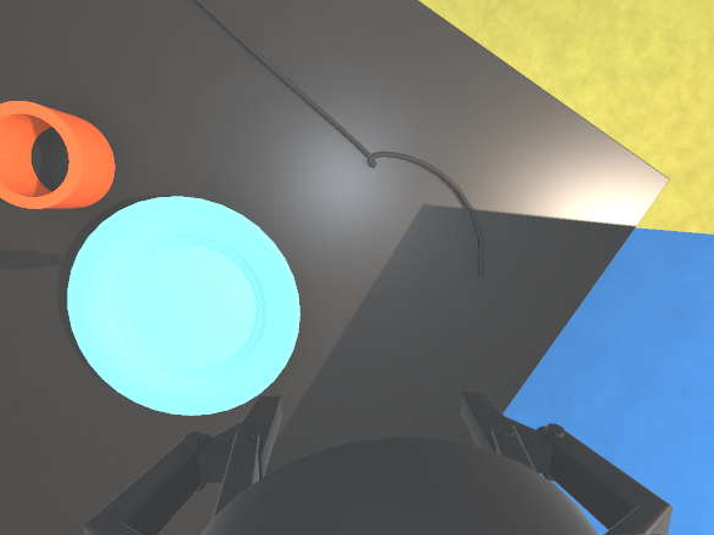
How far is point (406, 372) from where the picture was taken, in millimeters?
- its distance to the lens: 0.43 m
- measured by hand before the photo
430 mm
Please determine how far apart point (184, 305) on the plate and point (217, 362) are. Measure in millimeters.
78 mm
